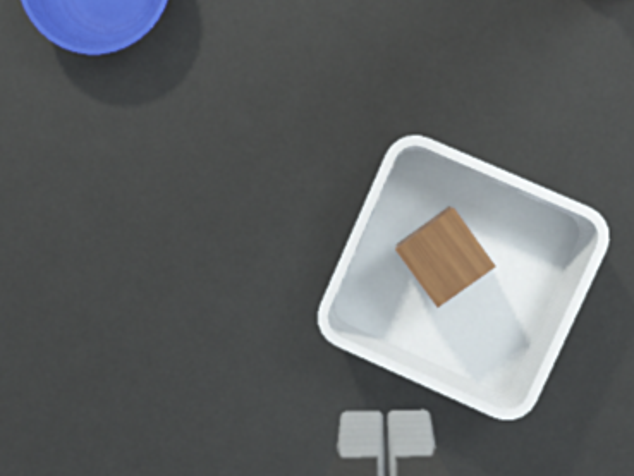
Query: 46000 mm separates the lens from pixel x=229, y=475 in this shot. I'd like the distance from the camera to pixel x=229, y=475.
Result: It looks closer to 429 mm, so I'd double-check that 46000 mm.
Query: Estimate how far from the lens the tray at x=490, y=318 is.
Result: Depth: 394 mm.
